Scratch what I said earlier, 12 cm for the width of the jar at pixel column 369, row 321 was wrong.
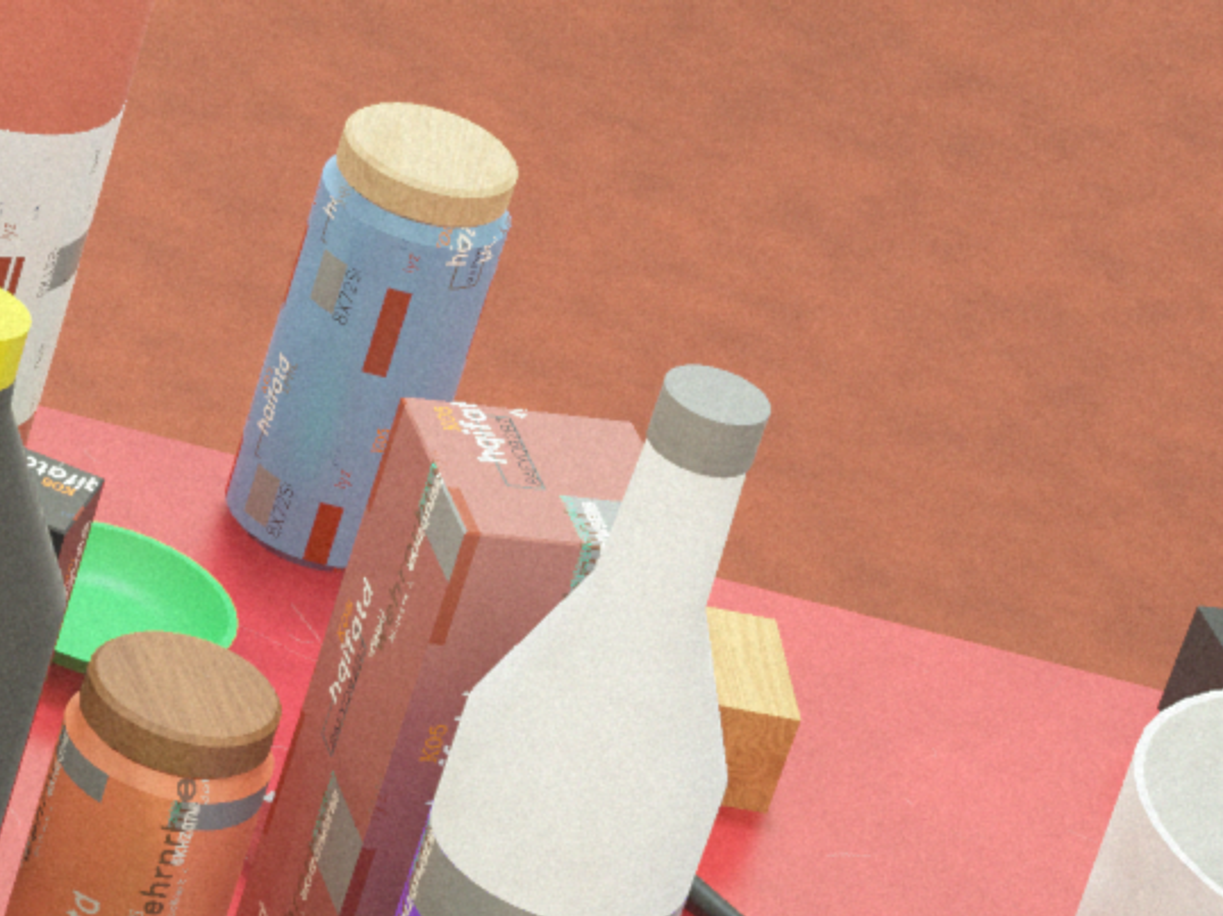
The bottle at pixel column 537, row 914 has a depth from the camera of 188 cm.
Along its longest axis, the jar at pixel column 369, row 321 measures 16 cm.
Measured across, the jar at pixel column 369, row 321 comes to 6 cm.
